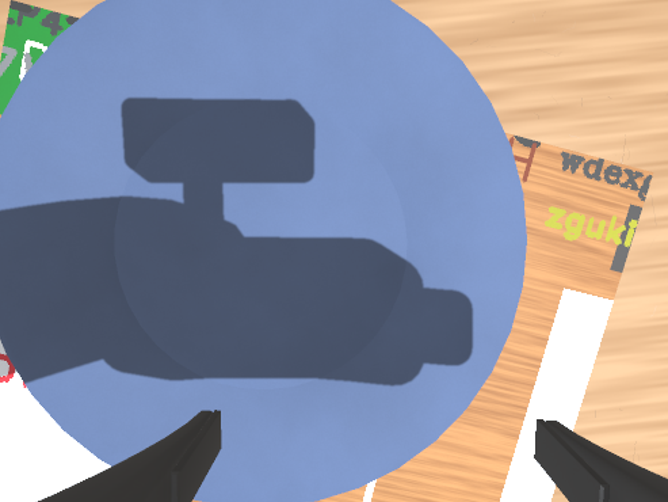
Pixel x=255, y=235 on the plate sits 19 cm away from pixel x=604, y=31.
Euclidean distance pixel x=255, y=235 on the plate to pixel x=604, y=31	19 cm
